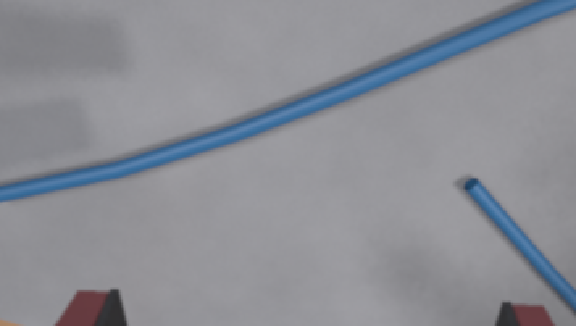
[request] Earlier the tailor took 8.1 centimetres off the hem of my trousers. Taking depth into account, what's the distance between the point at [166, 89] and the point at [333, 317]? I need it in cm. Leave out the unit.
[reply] 12.3
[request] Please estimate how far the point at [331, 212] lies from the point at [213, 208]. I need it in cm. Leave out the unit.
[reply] 4.5
